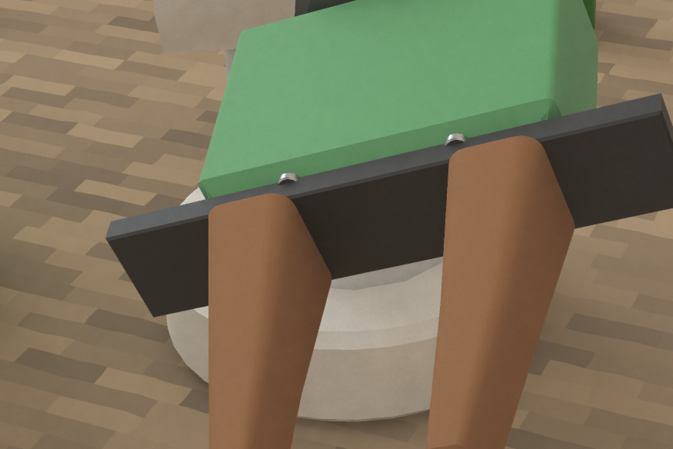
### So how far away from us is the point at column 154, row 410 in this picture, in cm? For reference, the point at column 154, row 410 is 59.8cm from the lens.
59.8cm.

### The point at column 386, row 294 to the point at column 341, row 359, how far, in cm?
About 2.8cm.

